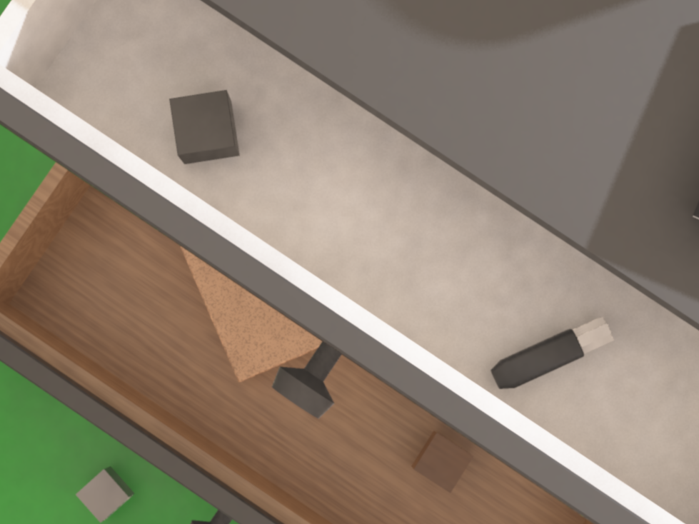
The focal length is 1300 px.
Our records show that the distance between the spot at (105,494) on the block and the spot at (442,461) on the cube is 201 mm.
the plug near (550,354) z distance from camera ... 576 mm
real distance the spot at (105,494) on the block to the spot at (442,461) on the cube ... 201 mm
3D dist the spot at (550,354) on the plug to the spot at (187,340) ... 279 mm
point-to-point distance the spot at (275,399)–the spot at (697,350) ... 283 mm
